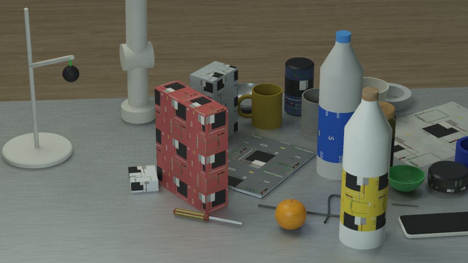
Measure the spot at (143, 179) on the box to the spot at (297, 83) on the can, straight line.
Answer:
~0.48 m.
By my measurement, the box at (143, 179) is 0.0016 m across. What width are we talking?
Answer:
That 0.0016 m doesn't fit this picture. I'd estimate 0.06 m.
